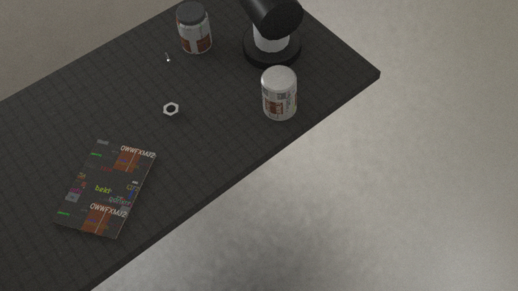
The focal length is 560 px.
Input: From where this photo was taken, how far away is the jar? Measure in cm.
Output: about 126.6 centimeters
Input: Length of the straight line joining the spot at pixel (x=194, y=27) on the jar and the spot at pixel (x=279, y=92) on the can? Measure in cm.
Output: about 27.4 centimeters
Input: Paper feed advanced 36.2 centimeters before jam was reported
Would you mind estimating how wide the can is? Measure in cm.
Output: about 7 centimeters
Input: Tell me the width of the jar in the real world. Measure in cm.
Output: about 6.9 centimeters
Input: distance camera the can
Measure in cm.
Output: about 114.1 centimeters
